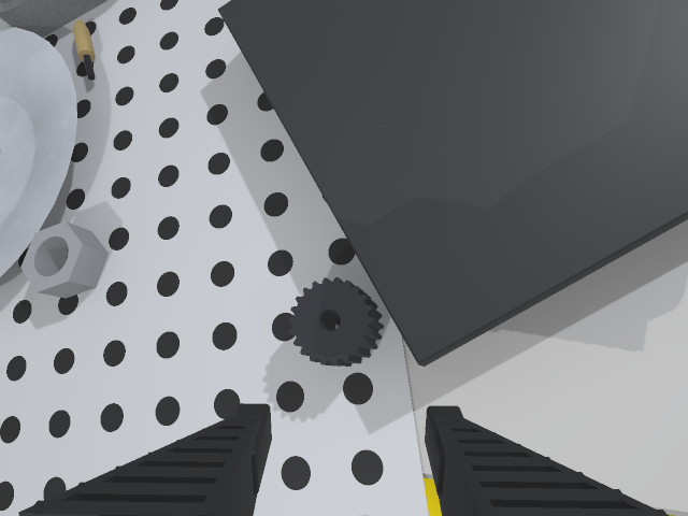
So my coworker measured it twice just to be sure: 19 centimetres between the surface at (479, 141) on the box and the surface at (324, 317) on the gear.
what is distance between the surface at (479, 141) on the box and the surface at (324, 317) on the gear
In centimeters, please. I'll go with the given 19 centimetres.
